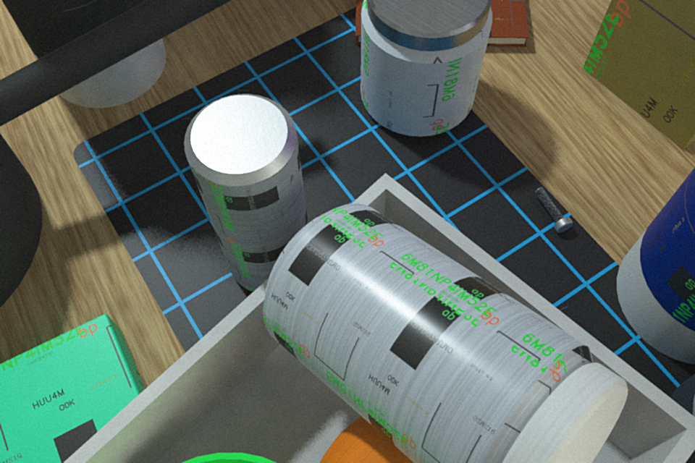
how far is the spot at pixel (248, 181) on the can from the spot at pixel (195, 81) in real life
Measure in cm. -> Around 23 cm.
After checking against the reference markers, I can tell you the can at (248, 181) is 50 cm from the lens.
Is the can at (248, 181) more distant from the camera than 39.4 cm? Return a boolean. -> True
